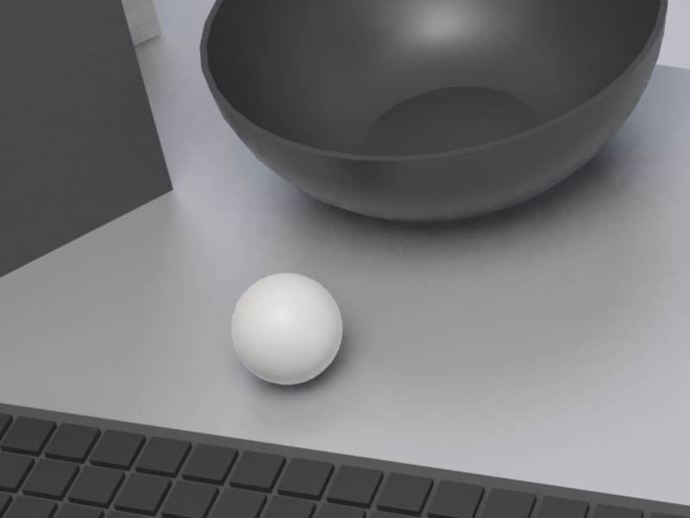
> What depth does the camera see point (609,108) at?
About 821 millimeters
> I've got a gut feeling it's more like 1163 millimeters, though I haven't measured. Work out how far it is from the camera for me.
About 821 millimeters
